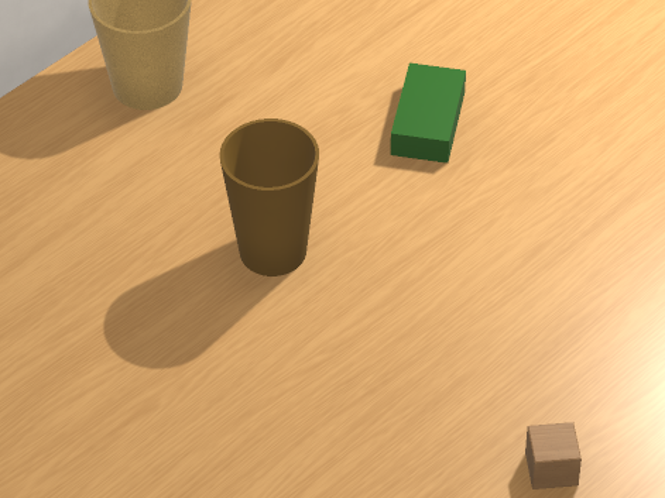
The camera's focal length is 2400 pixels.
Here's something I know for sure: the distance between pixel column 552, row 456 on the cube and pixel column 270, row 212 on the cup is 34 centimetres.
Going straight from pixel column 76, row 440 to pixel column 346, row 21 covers 59 centimetres.
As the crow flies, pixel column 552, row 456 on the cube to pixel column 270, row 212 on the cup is 34 centimetres.
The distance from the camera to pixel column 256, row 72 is 243 centimetres.
